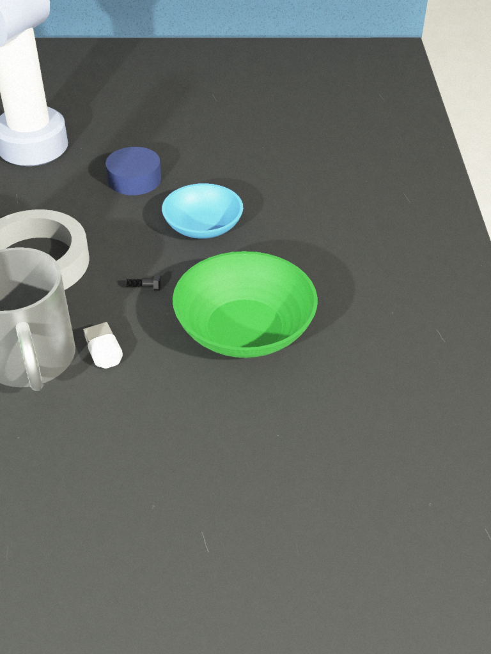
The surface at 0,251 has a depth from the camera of 0.7 m.
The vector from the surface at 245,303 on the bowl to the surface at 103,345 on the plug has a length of 0.14 m.
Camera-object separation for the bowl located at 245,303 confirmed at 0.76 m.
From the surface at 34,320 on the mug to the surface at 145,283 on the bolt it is 0.14 m.
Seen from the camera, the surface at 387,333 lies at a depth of 0.74 m.
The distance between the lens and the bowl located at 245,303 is 0.76 m.
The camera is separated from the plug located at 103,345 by 0.7 m.
